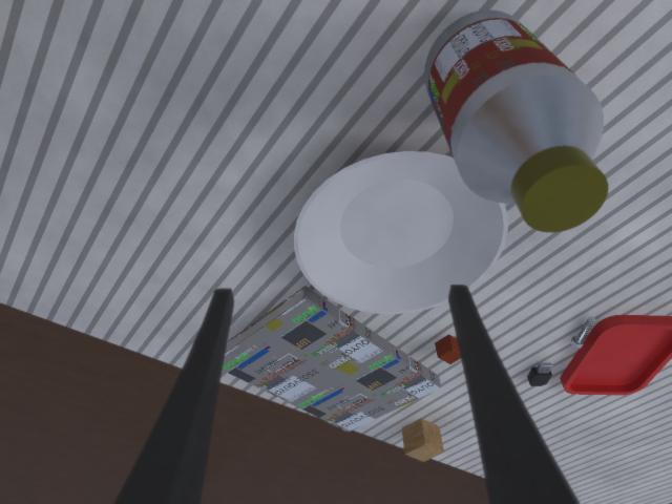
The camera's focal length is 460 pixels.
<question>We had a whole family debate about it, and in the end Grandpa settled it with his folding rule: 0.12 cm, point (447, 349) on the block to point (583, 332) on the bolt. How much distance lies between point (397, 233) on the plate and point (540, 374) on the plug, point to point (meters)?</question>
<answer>0.239 metres</answer>
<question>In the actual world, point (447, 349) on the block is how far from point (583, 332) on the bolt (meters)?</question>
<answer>0.12 cm can't be right. It looks like about 0.124 metres.</answer>
